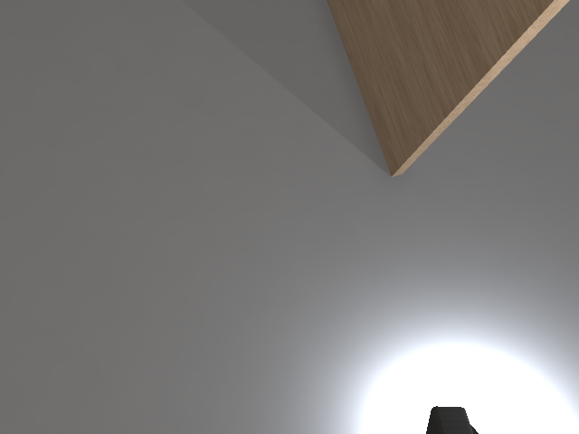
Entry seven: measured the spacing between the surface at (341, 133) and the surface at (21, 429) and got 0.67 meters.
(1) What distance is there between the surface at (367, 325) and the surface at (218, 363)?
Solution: 0.24 meters
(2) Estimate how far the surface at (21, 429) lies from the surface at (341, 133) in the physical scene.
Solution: I get 0.67 meters.
